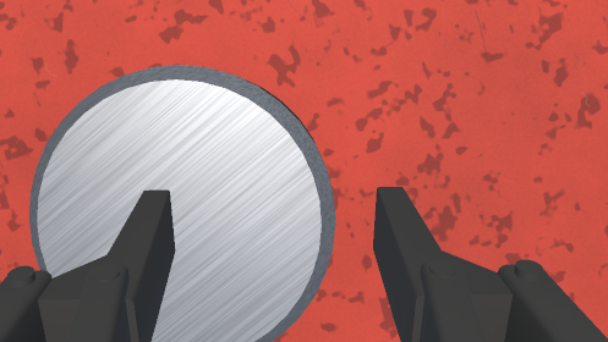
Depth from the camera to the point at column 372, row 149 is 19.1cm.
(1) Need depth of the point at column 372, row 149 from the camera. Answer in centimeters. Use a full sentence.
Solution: The point at column 372, row 149 is at a depth of 19.1cm.
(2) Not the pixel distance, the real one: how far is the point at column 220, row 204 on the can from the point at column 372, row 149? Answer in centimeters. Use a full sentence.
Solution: A string stretched from the point at column 220, row 204 on the can to the point at column 372, row 149 would measure 5.8cm.
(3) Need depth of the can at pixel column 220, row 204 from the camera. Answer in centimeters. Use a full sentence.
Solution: Along the camera's viewing axis, the can at pixel column 220, row 204 is 15.7cm out.
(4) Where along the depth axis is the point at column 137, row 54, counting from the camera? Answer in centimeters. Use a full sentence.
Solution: The point at column 137, row 54 has a depth from the camera of 18.6cm.
